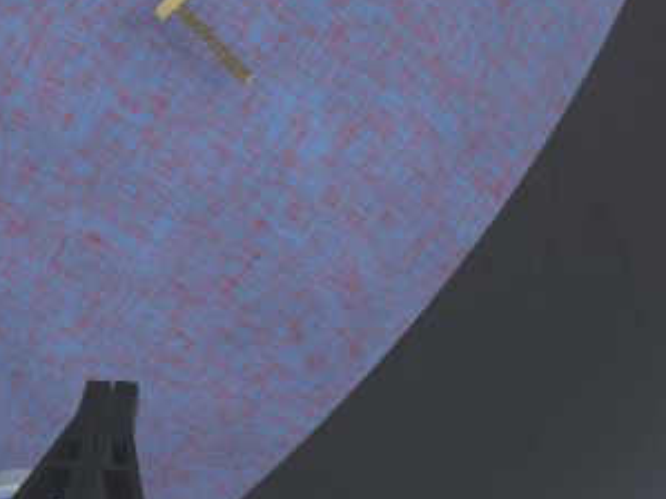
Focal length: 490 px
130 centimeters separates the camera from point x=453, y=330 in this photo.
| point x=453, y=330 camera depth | 130 centimeters. |
